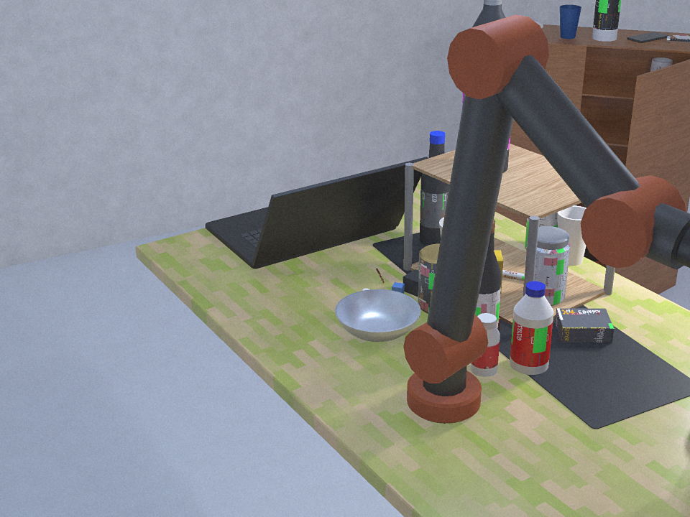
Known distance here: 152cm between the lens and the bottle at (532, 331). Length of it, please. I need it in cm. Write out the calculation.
Depth ≈ 152.0 cm (from the question)
Opposite edges: (528, 374), (536, 281)
Apparent size = sqrt((536 - 528)^2 + (374 - 281)^2) = 93 px
Focal length ≈ 960 px
Actual size = depth * apparent size / focal length = 152.0 * 93 / 960 = 14.7 cm
